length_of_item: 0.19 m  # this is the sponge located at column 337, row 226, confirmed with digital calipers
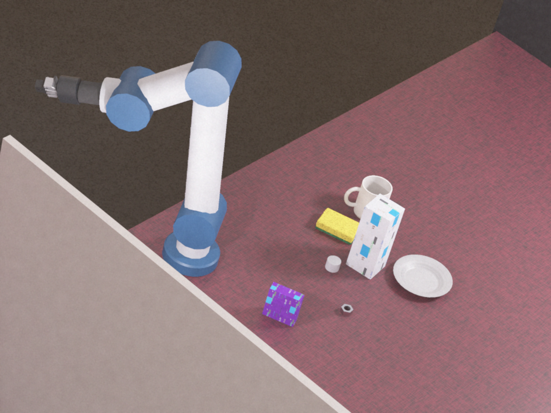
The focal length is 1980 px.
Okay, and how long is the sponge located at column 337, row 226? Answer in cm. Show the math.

Physical size ≈ 19.0 cm, as given
Answer: 19.0 cm
